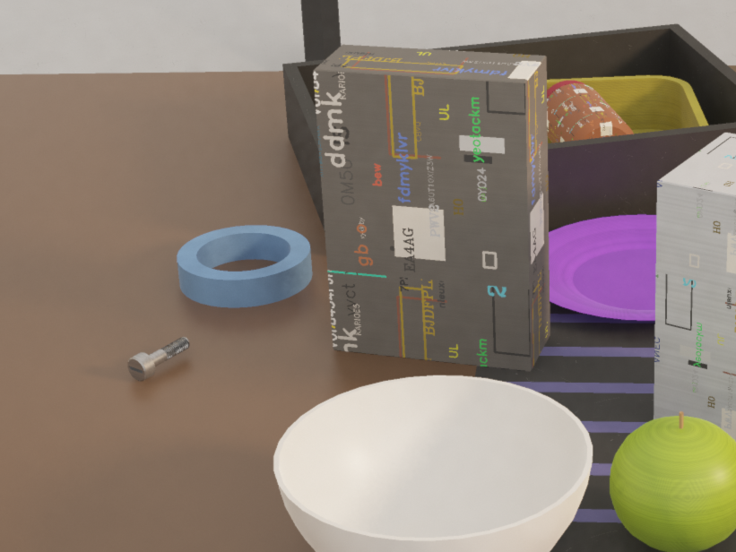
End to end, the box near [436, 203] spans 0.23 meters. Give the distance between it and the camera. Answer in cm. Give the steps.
True span ≈ 23.0 cm, as given
Edges: (429, 49), (433, 360)
Apparent span = √((433 − 429)² + (360 − 49)²) = 311 px
Focal length ≈ 1730 px
Depth = focal length × true span / apparent span = 1730 × 23.0 / 311 = 127.9 cm
